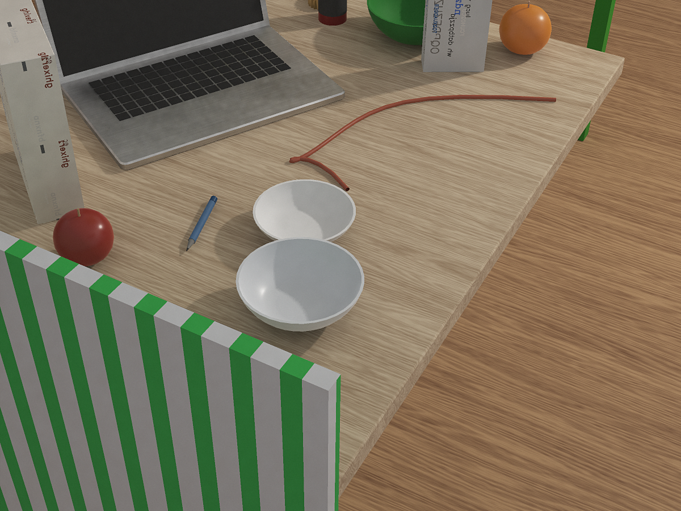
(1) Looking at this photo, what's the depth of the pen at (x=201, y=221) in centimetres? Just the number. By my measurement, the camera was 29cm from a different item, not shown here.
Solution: 120.4
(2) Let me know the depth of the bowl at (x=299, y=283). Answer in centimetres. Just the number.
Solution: 113
